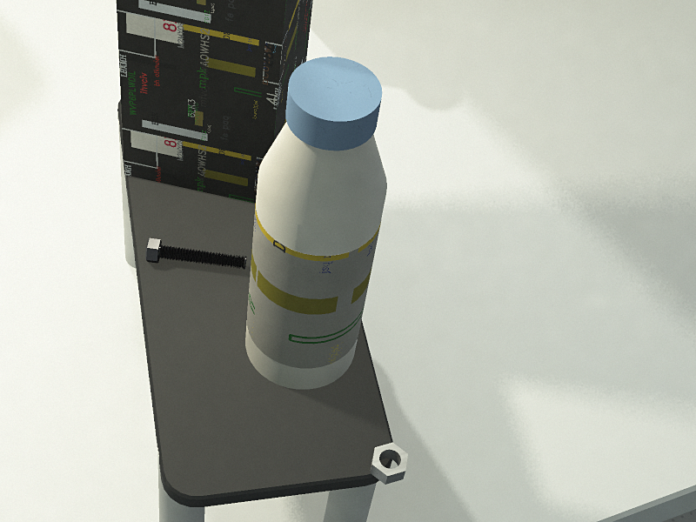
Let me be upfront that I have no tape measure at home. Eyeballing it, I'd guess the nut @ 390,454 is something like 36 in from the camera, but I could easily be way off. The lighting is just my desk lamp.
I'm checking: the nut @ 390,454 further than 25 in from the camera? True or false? False.
